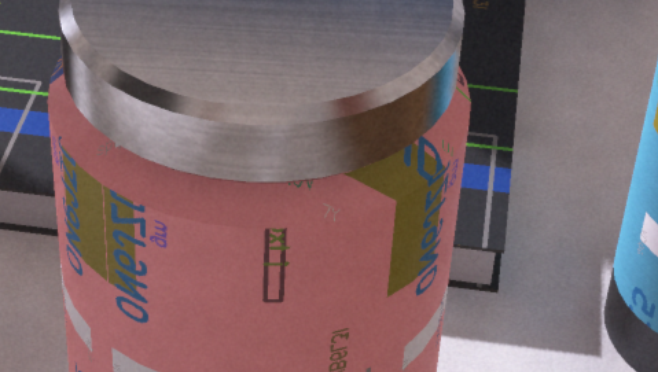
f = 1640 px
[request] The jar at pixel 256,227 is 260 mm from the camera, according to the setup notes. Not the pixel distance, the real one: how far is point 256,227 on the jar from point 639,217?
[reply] Around 137 mm
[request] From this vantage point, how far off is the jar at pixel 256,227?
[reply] 260 mm
